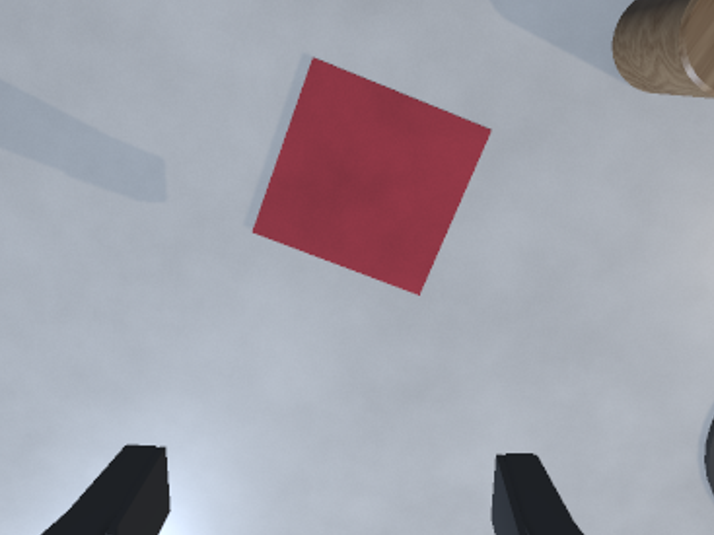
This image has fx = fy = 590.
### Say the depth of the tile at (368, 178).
~22.4cm

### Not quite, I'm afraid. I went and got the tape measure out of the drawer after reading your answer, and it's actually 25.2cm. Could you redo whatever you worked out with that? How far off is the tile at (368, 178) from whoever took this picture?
25.2cm

